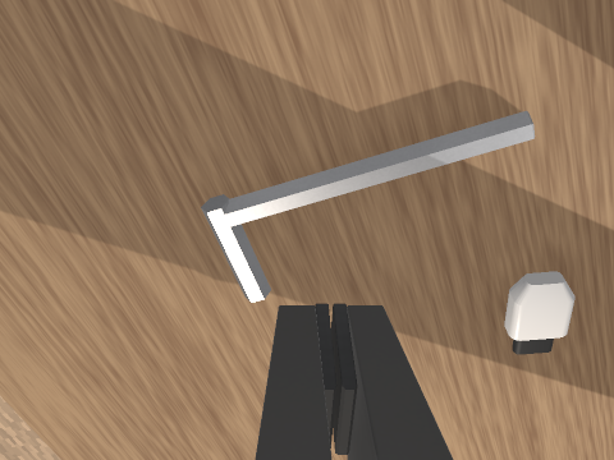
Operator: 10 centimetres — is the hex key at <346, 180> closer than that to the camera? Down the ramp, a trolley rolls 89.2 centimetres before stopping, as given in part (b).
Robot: no
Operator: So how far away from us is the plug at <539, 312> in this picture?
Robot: approximately 17.8 centimetres
